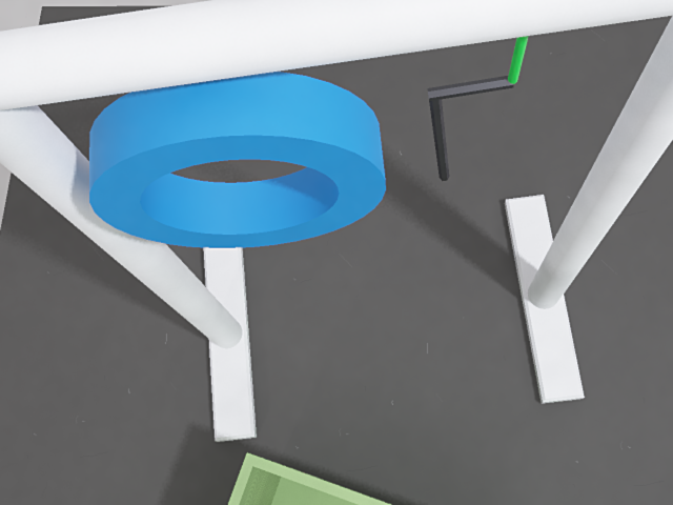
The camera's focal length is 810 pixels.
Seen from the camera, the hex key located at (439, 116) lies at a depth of 31.3 centimetres.
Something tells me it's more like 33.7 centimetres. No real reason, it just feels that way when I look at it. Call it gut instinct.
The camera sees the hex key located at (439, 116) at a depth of 31.3 centimetres.
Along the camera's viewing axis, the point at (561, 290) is 56.2 centimetres out.
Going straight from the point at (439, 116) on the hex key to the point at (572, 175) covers 37.3 centimetres.
